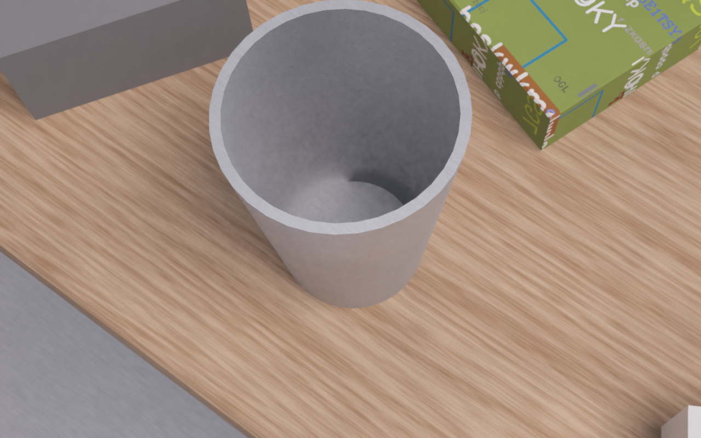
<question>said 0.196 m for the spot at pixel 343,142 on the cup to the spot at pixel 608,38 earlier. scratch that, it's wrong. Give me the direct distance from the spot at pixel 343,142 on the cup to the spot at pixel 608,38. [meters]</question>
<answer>Measured point to point, the spot at pixel 343,142 on the cup and the spot at pixel 608,38 are 0.098 m apart.</answer>
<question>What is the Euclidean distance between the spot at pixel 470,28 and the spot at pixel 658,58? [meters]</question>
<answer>The 3D distance between the spot at pixel 470,28 and the spot at pixel 658,58 comes to 0.066 m.</answer>
